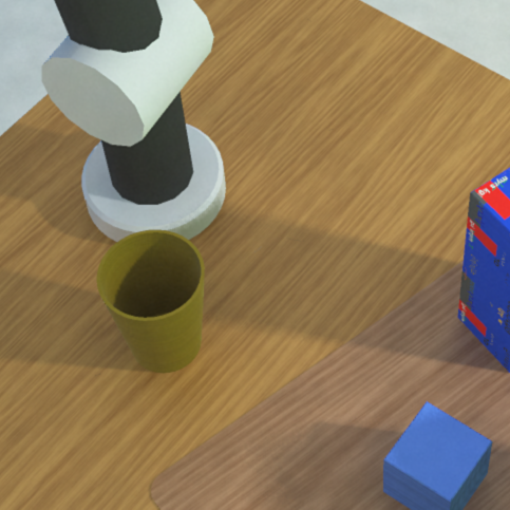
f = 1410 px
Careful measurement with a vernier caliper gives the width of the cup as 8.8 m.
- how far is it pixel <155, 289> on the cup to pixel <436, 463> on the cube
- approximately 30.3 cm
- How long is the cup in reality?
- approximately 12.4 cm
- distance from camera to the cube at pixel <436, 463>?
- approximately 112.2 cm
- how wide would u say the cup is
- That 8.8 m doesn't fit this picture. I'd estimate 8.8 cm.
